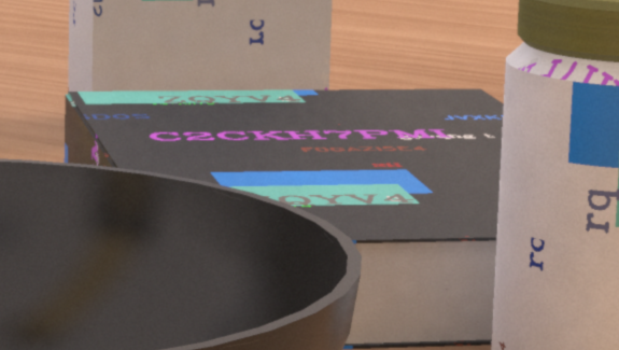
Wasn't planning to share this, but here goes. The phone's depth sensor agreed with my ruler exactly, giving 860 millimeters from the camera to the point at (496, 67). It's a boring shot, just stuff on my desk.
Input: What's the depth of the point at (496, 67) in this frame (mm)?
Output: 860 millimeters
